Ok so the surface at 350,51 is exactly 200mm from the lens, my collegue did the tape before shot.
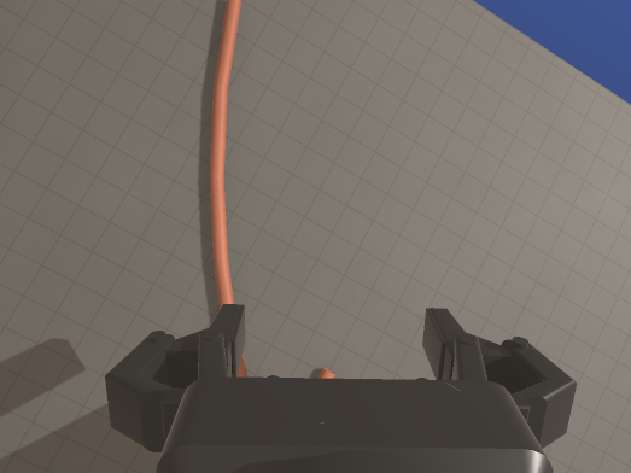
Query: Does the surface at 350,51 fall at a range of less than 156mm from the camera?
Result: no
